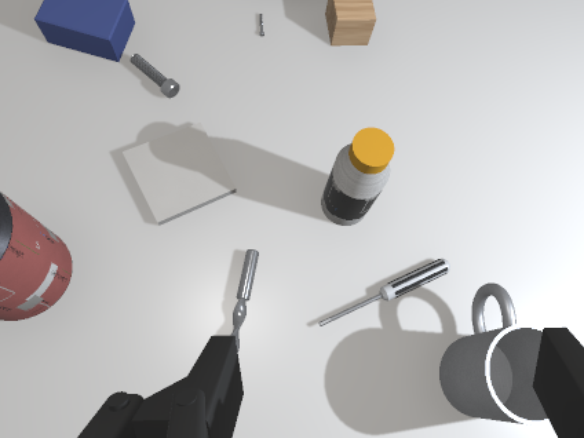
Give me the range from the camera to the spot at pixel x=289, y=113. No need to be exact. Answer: Roughly 46 centimetres
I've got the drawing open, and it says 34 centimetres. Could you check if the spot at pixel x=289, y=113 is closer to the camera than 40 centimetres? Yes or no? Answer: Yes
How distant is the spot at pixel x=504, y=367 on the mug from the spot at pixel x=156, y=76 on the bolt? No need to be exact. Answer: Roughly 29 centimetres
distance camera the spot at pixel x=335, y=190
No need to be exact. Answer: Roughly 28 centimetres
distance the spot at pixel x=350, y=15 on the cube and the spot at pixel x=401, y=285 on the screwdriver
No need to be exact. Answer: Roughly 19 centimetres
